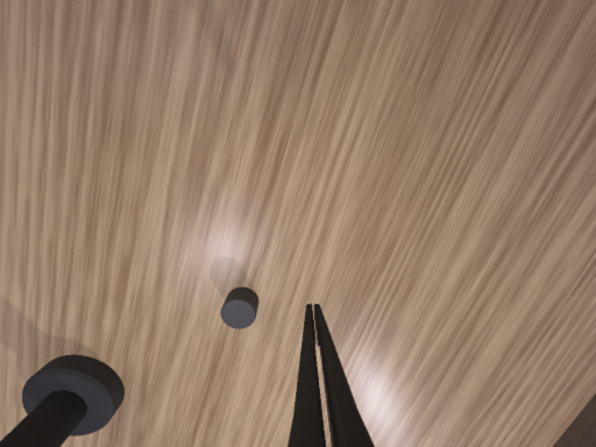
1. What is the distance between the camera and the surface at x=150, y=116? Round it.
0.19 m.
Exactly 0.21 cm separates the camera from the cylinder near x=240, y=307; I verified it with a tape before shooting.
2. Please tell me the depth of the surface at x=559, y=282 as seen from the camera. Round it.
0.24 m.
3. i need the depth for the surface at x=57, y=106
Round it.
0.19 m.
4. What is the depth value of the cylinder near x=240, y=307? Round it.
That 0.21 cm doesn't fit this picture. I'd estimate 0.21 m.
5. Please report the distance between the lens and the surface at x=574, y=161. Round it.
0.21 m.
